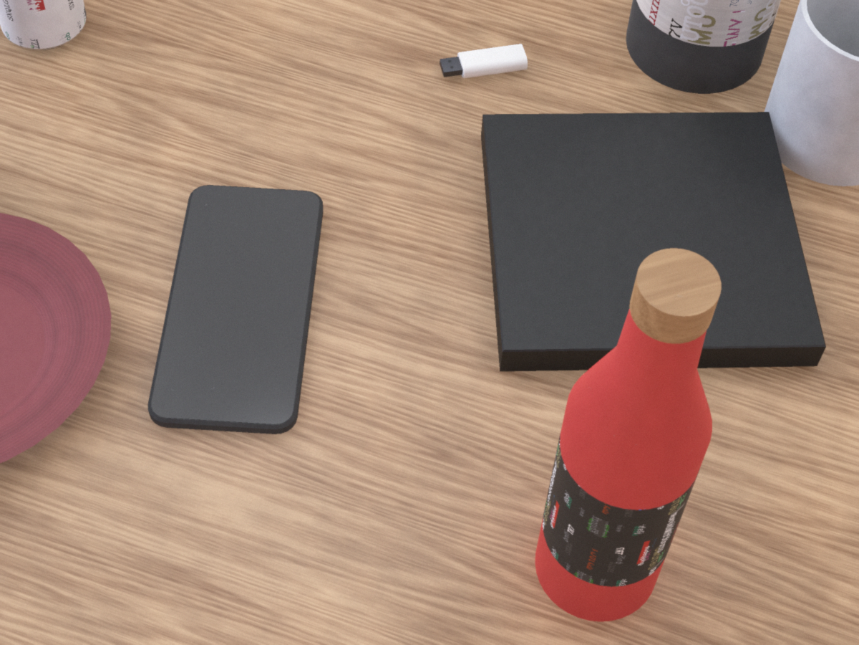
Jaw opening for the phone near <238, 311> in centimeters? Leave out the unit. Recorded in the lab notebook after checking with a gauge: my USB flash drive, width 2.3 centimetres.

7.8

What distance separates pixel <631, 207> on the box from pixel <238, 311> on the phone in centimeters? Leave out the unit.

22.7

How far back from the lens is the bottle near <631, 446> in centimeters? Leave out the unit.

54.4

